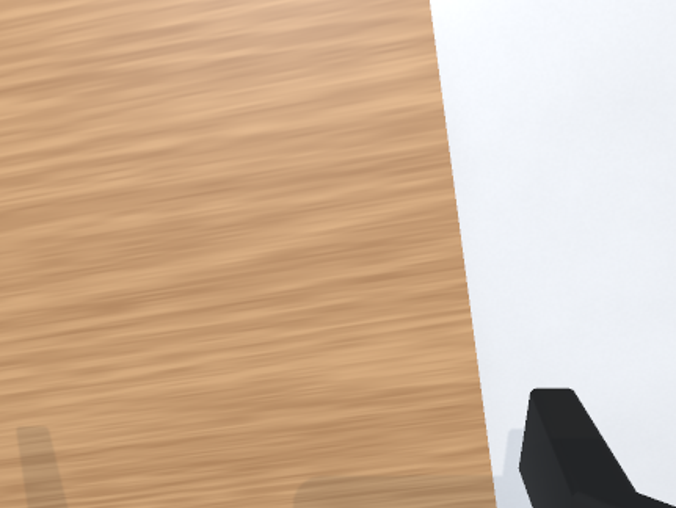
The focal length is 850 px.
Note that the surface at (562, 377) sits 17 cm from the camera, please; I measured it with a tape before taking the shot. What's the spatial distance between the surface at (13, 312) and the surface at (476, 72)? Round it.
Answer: Approx. 10 cm.
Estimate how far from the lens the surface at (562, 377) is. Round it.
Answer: 17 cm.
